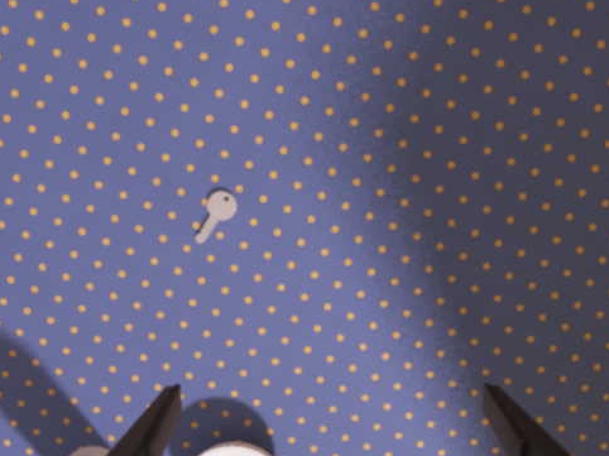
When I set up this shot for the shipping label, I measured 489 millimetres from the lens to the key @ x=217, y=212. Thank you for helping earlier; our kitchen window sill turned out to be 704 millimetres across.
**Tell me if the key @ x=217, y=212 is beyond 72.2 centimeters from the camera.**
nope

